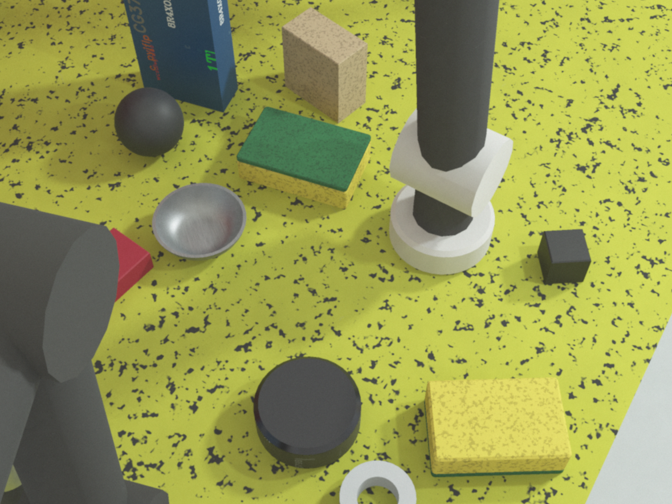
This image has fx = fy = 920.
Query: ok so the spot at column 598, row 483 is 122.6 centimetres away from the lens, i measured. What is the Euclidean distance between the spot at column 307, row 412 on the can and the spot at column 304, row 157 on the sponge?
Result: Taking depth into account, the spot at column 307, row 412 on the can and the spot at column 304, row 157 on the sponge are 23.6 centimetres apart.
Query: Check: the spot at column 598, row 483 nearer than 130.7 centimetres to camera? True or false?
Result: True.
